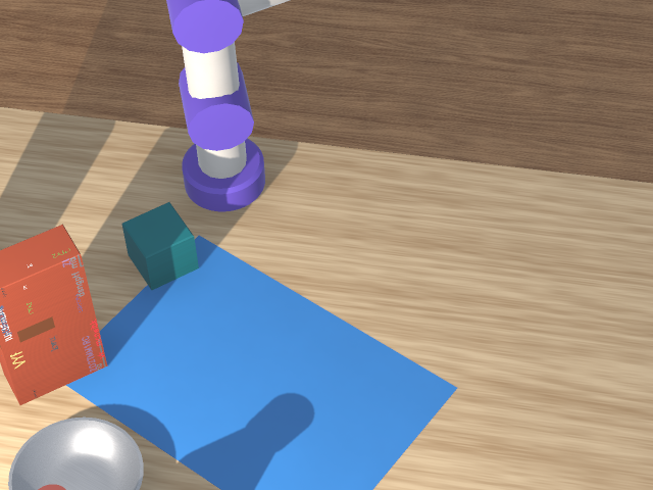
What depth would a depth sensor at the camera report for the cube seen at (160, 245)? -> Around 1.46 m.
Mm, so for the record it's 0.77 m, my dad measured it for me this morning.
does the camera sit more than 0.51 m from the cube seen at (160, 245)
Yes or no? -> yes
